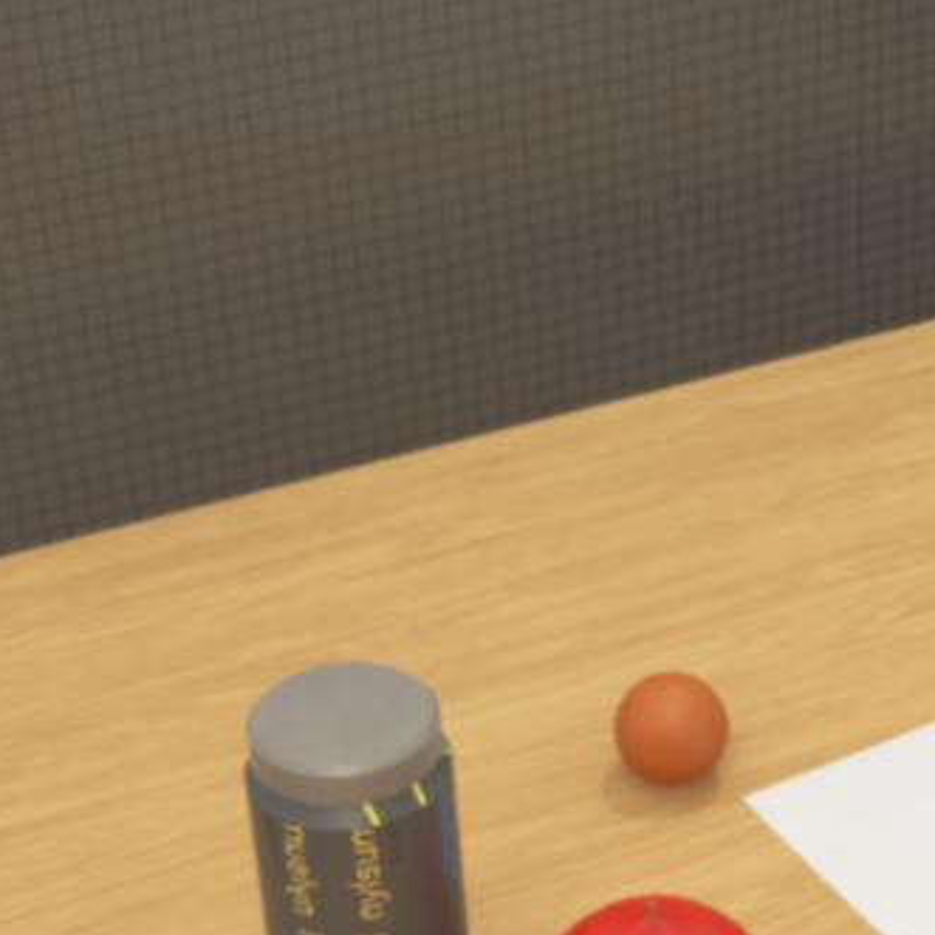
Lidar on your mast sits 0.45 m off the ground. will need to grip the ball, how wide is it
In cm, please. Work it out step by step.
Depth ≈ 118.4 cm
Edges: (614, 730), (727, 730)
Apparent size = 727 − 614 = 113 px
Focal length ≈ 3230 px
Actual size = depth × apparent size ÷ focal length = 118.4 × 113 ÷ 3230 = 4.1 cm
